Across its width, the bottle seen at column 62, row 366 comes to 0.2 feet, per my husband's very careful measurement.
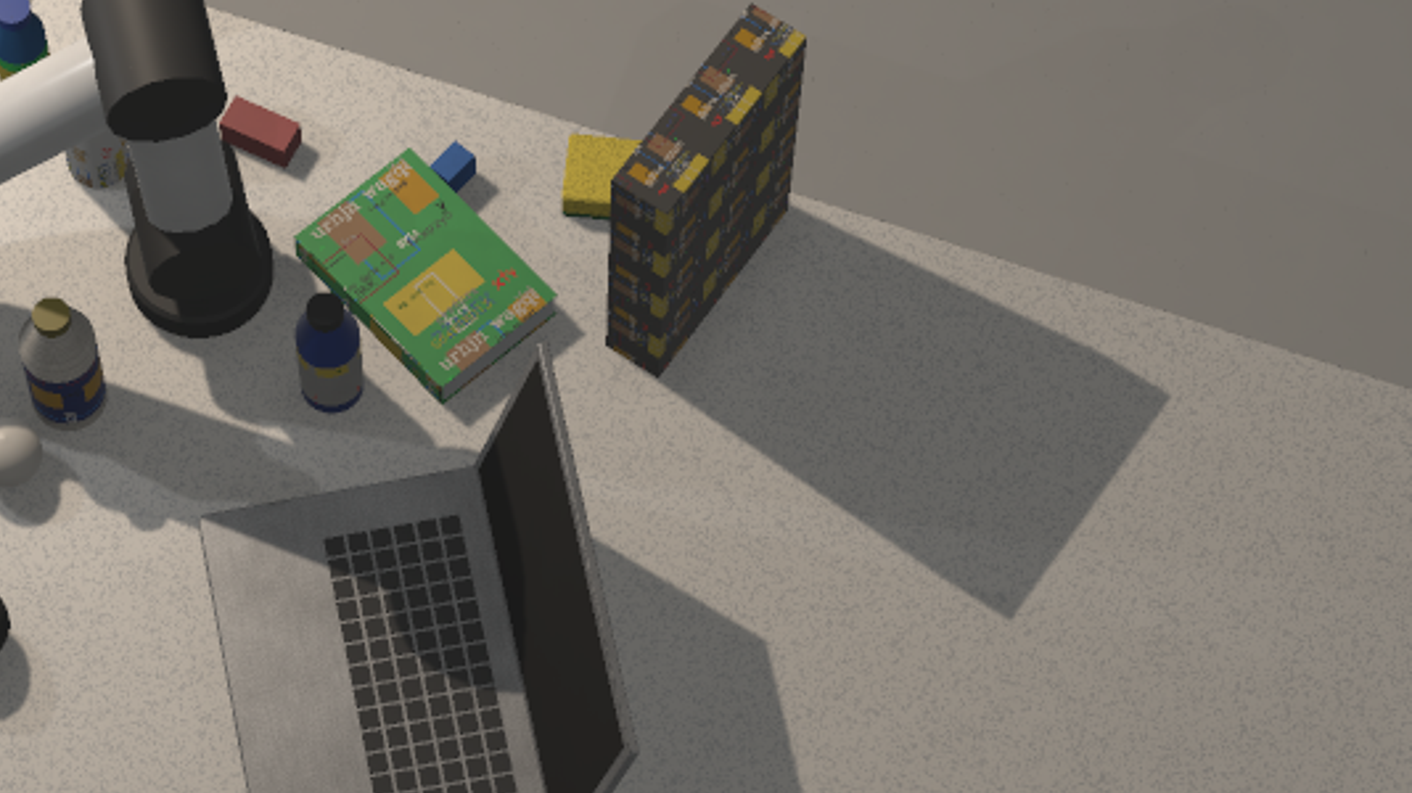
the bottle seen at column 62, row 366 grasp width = 0.2 feet
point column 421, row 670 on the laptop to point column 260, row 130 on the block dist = 1.6 feet
